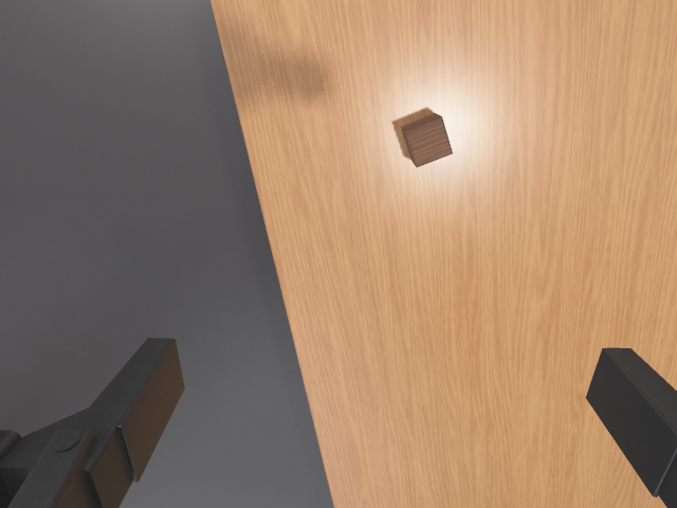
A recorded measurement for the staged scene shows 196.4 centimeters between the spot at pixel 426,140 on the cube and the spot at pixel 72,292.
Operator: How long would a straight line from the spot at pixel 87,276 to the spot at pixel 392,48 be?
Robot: The segment joining the spot at pixel 87,276 and the spot at pixel 392,48 has a length of 186.3 centimeters.
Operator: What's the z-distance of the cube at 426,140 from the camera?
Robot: The z-distance from the camera to the cube at 426,140 is 45.7 centimeters.
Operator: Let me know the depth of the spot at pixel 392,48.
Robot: The spot at pixel 392,48 is at a depth of 45.9 centimeters.
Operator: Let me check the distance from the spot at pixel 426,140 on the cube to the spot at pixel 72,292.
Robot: The Euclidean distance from the spot at pixel 426,140 on the cube to the spot at pixel 72,292 measures 196.4 centimeters.
